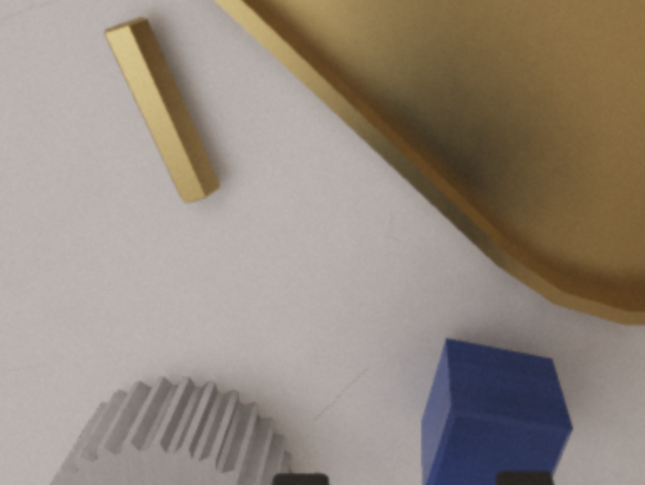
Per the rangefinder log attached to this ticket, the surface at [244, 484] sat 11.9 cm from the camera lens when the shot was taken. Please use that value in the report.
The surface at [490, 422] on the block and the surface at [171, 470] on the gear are 5.2 cm apart.
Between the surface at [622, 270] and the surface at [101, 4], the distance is 8.8 cm.
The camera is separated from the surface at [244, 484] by 11.9 cm.
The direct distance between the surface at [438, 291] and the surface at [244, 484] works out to 4.5 cm.
